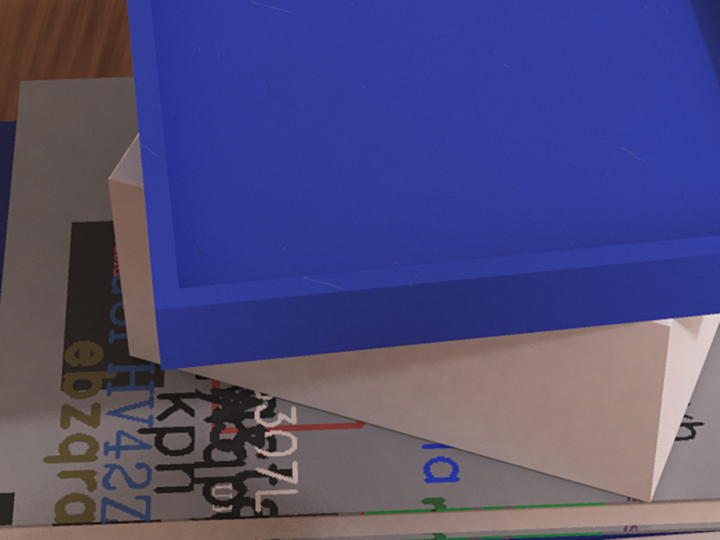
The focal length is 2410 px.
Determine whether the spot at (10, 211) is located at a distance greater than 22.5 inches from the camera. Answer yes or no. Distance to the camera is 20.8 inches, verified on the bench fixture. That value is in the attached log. no
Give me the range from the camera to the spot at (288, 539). 18.7 inches from the camera.
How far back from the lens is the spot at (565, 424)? 18.2 inches.
